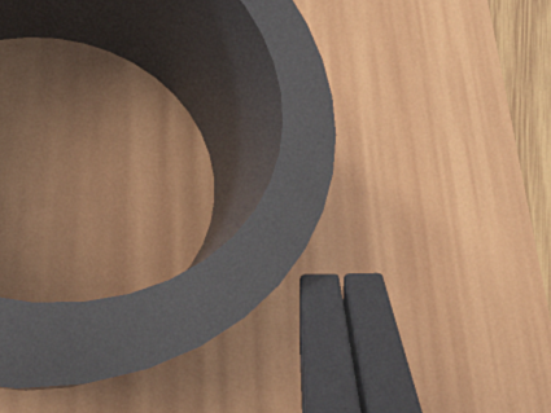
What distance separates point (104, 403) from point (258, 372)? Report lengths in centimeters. 4
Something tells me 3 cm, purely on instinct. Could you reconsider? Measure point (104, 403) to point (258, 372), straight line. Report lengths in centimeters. 4
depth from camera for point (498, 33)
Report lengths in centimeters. 22
